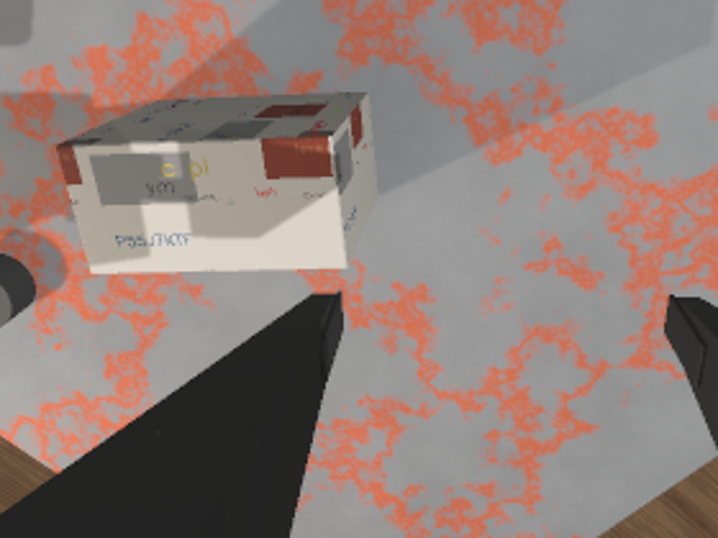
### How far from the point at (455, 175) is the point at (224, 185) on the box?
Roughly 140 mm in a straight line.

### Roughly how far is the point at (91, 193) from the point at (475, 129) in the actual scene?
I'd say 194 mm.

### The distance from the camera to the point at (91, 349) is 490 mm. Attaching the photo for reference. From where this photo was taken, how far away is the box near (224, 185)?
The camera is 305 mm from the box near (224, 185).

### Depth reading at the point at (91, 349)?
490 mm.

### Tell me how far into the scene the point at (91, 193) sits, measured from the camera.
That's 318 mm.

